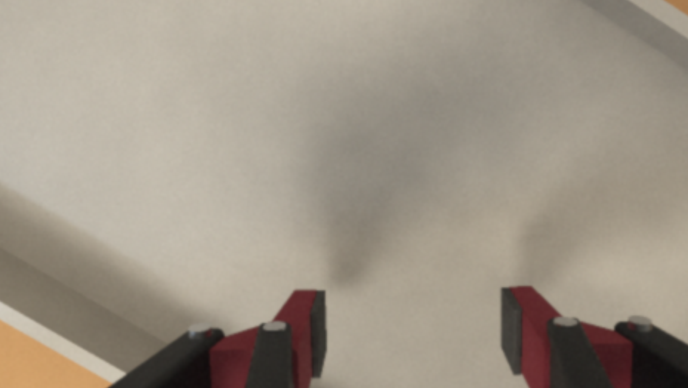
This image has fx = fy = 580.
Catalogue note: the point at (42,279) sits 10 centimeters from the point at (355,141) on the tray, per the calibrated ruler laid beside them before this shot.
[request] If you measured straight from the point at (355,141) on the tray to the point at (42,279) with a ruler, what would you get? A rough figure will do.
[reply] 10 centimeters
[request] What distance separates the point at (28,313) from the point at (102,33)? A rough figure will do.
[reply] 8 centimeters
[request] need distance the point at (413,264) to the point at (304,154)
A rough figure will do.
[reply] 5 centimeters
